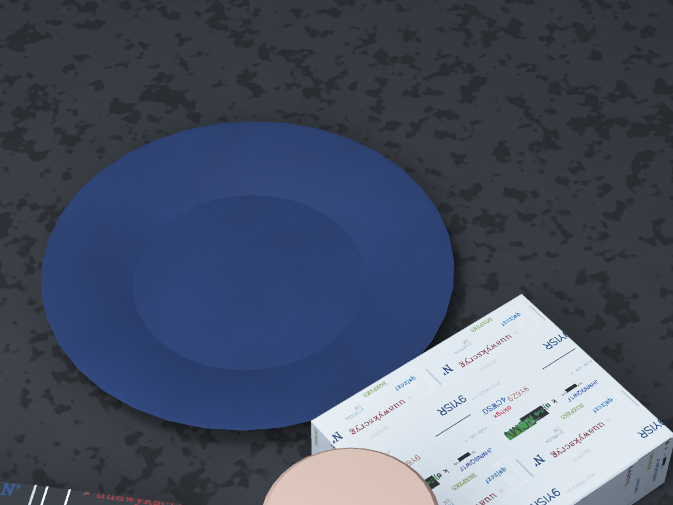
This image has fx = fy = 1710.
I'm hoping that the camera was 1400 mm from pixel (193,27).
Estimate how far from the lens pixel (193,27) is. Roughly 993 mm from the viewpoint.
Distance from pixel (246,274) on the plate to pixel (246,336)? Approximately 40 mm.
